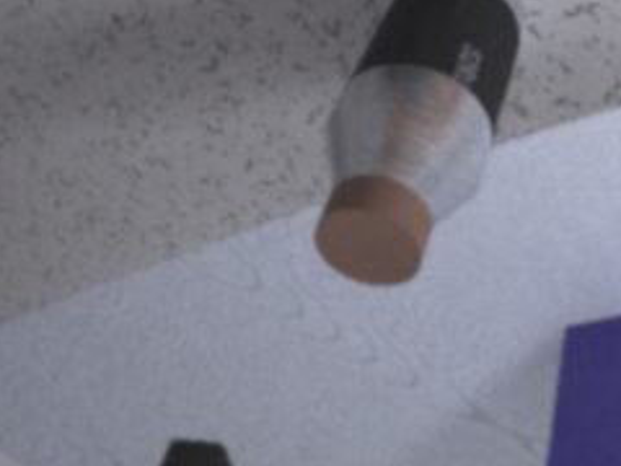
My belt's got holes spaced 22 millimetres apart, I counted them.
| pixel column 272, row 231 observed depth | 1786 millimetres |
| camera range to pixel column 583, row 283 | 1561 millimetres |
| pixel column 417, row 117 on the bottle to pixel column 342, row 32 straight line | 113 millimetres |
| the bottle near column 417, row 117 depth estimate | 201 millimetres |
